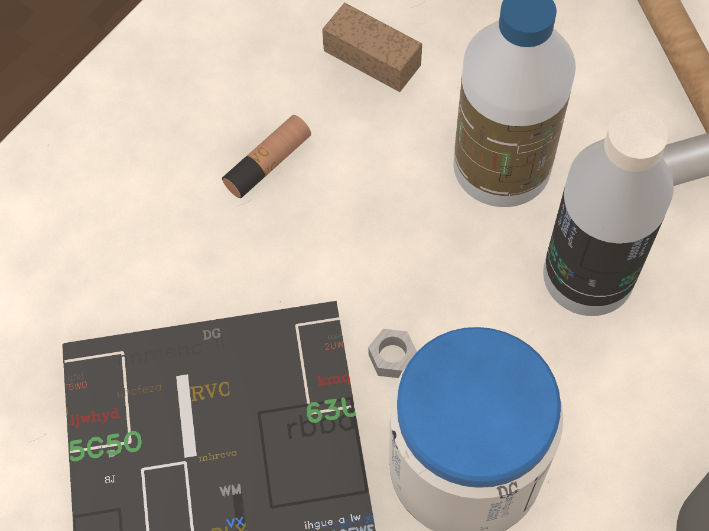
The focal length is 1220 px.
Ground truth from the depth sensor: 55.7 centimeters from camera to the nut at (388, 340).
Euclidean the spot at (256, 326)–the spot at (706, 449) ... 20.8 centimeters
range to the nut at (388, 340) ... 55.7 centimeters
